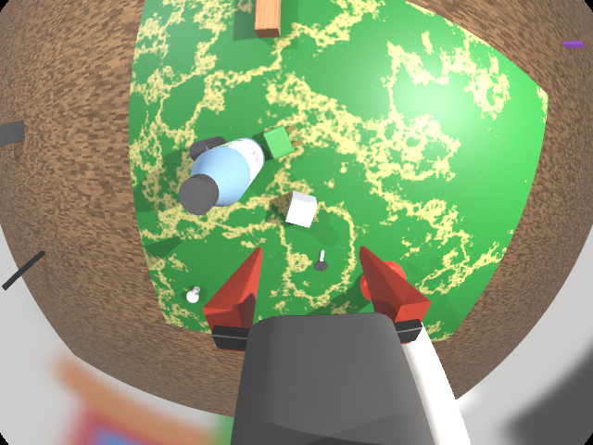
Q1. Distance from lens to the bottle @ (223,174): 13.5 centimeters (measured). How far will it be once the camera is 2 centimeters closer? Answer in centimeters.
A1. 11.5 centimeters

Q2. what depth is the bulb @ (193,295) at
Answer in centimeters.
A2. 30.8 centimeters

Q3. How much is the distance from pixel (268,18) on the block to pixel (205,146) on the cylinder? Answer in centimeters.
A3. 13.8 centimeters

